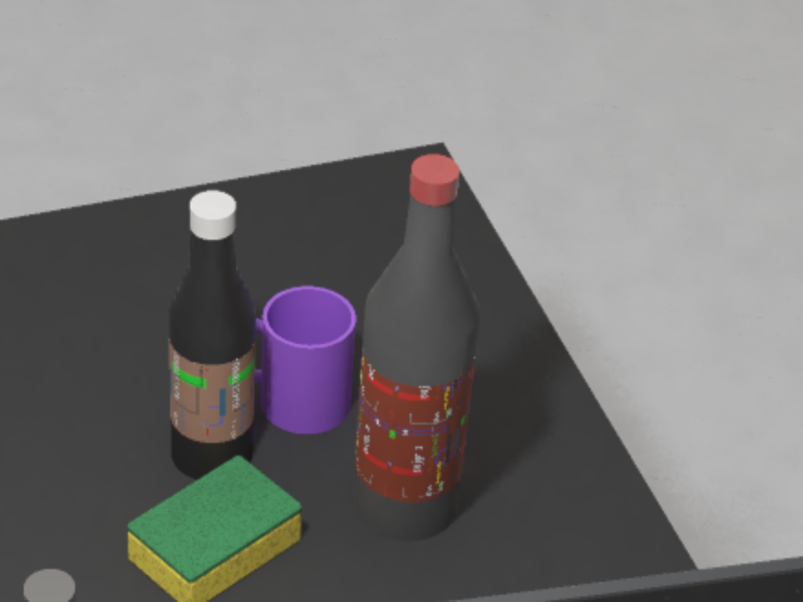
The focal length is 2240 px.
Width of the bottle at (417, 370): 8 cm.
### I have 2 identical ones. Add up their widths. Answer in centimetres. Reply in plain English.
Going by the figure you gave, it's 16 cm.

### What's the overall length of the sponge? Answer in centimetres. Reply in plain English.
The span of the sponge along its longest direction is 12 cm.

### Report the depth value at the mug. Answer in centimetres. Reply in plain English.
The range from the camera to the mug is 176 cm.

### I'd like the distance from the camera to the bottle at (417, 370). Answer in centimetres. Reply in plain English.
The bottle at (417, 370) sits 160 cm from the camera.

